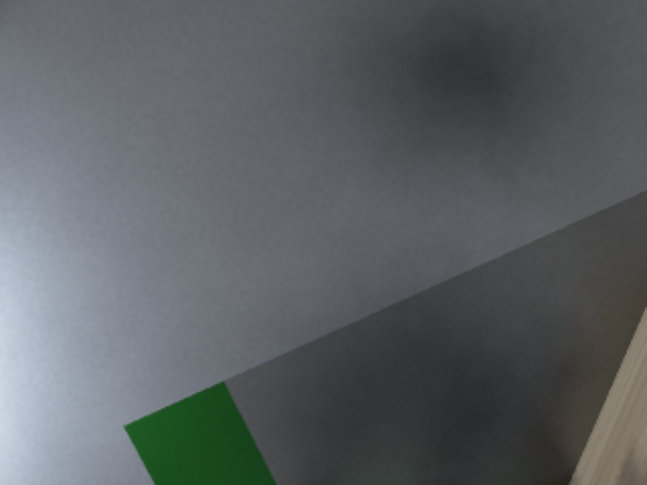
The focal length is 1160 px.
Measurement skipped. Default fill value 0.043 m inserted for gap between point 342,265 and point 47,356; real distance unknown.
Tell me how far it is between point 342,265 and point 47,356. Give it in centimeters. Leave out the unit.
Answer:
4.7
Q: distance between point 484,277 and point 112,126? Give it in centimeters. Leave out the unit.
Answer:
5.8
